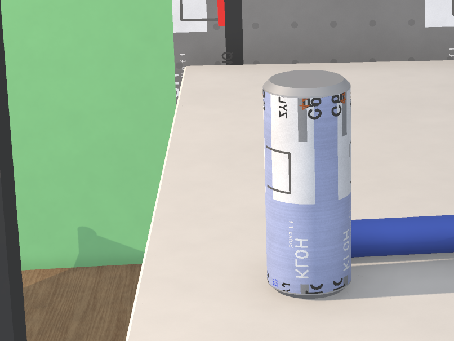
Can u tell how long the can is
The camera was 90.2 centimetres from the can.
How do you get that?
Distance from the camera: about 90.2 cm (as stated)
Opposite edges: (306, 70), (307, 298)
Size in pixels = sqrt((307 - 306)^2 + (298 - 70)^2) = 228 px
Focal length: about 1470 px
Actual size = distance from the camera * size in pixels / focal length = 90.2 * 228 / 1470 = 14.0 cm
